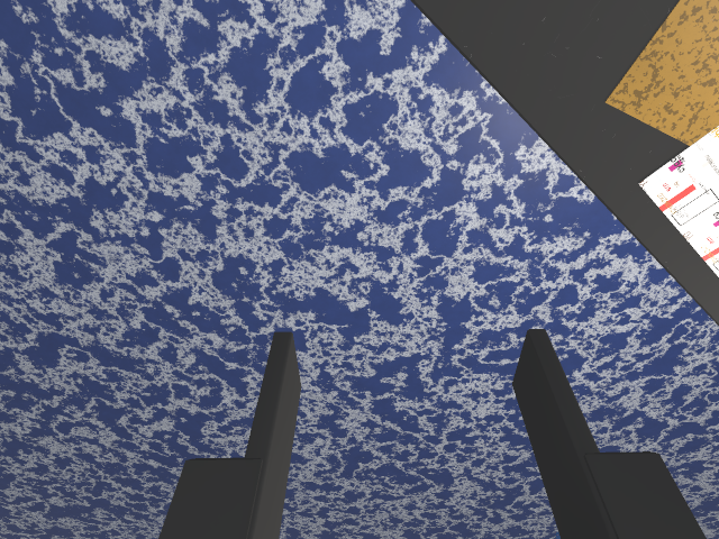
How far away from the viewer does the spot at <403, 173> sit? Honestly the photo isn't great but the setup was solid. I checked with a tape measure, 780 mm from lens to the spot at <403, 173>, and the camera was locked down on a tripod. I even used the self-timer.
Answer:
780 mm
